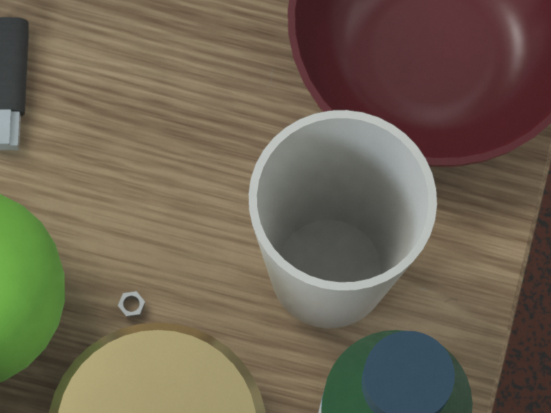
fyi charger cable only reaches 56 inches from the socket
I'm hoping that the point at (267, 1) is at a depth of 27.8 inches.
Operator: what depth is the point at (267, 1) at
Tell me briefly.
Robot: 34.8 inches from the camera.
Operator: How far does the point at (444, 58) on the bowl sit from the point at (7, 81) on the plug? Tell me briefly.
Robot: Roughly 7.2 inches in a straight line.
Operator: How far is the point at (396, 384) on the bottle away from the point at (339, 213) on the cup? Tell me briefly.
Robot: About 6.9 inches.
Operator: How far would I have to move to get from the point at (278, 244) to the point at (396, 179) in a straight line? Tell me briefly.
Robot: Looks like 2.8 inches.
